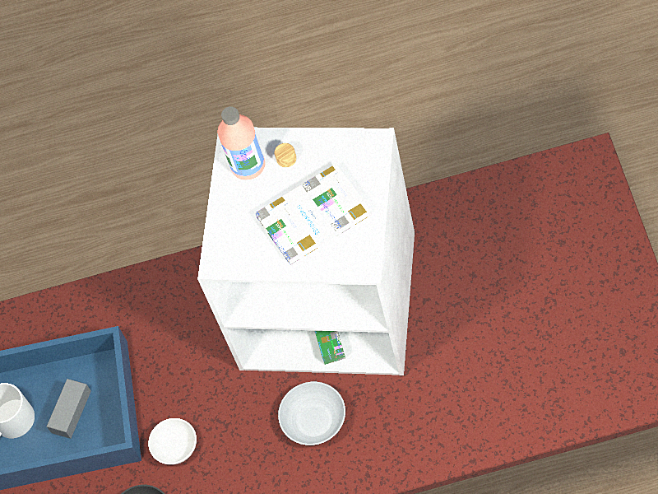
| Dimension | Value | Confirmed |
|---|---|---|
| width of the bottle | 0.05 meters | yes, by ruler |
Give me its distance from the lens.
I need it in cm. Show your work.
True span ≈ 5.0 cm (given)
Opposite edges: (223, 148), (257, 137)
Span in pixels = √((257 - 223)² + (148 - 137)²) = 36 px
Focal length ≈ 1730 px
Distance from the camera = focal length × true span / span in pixels = 1730 × 5.0 / 36 = 240.3 cm
